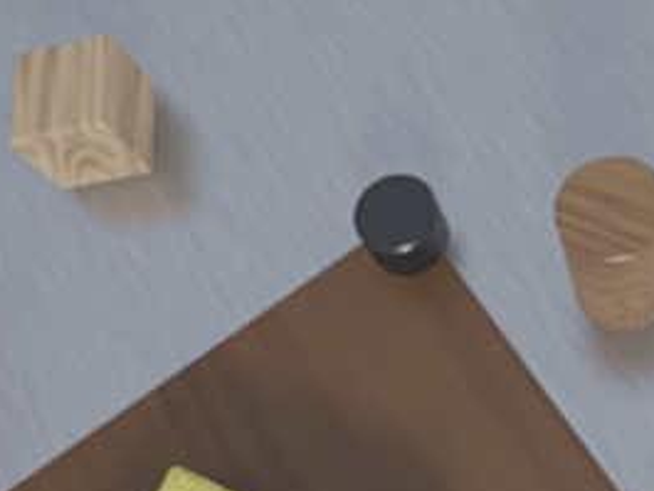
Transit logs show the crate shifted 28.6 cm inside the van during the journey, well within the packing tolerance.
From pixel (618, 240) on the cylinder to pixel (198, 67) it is 19.4 cm.
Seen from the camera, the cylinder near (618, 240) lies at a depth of 28 cm.
